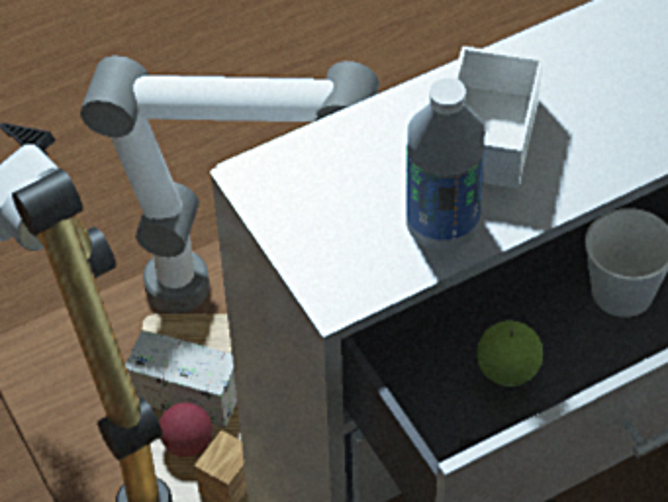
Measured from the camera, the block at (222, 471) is 2.29 metres away.
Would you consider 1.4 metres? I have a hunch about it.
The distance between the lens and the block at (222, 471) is 2.29 metres.
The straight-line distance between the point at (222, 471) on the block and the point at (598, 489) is 0.45 metres.
